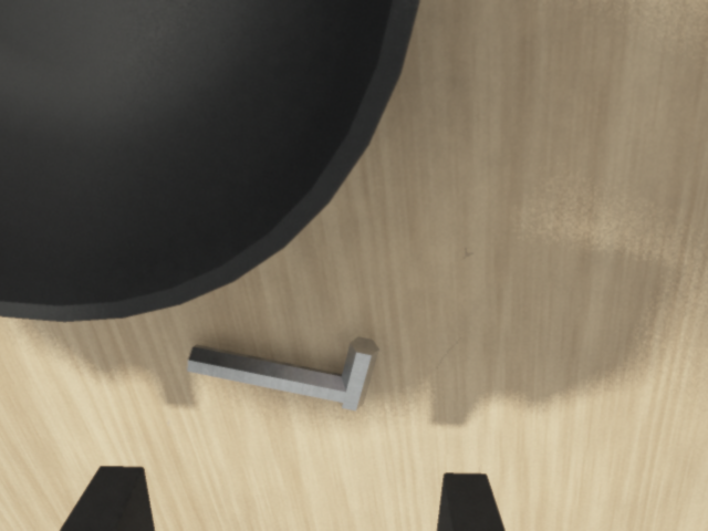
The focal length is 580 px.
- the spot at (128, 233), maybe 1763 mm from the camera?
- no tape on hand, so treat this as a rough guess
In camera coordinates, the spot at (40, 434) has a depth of 147 mm.
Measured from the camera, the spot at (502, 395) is 131 mm away.
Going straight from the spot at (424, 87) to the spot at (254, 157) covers 32 mm.
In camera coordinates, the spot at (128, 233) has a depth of 95 mm.
